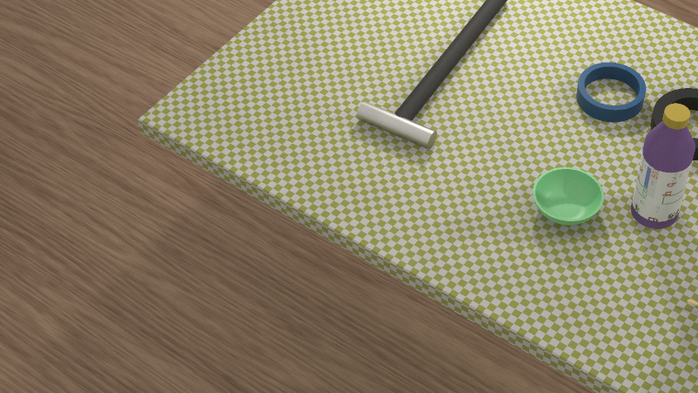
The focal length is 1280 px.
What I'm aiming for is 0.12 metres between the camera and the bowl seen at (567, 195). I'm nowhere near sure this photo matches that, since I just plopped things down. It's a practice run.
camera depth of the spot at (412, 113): 1.73 metres.
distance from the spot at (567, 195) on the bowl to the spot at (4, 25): 1.62 metres.
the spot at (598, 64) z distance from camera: 1.77 metres.
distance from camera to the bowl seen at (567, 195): 1.64 metres.
